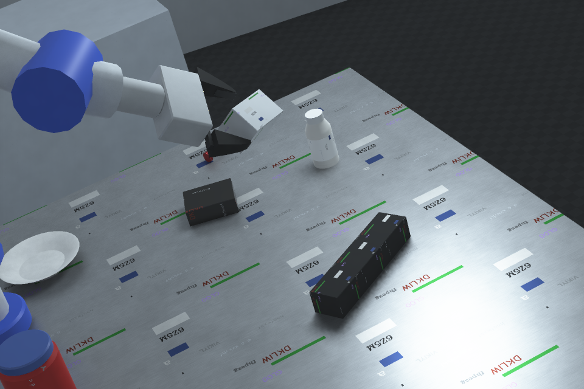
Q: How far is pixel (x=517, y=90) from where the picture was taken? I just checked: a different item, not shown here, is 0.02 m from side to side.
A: Around 3.87 m.
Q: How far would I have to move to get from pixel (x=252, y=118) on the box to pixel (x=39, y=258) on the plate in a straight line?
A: About 0.6 m apart.
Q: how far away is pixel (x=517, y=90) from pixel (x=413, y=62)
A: Estimated: 0.47 m.
